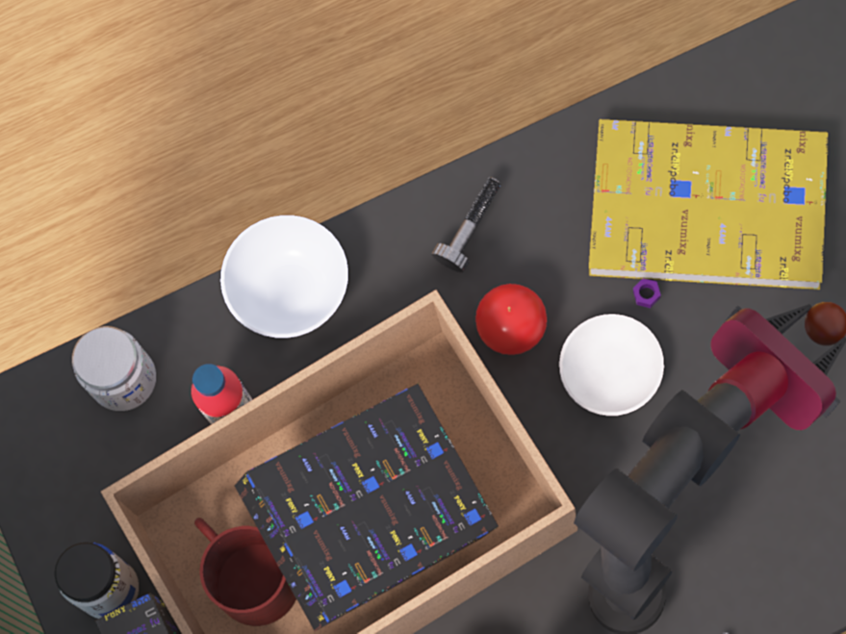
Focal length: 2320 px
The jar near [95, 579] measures 0.06 m across.
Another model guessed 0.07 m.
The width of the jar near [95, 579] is 0.06 m.
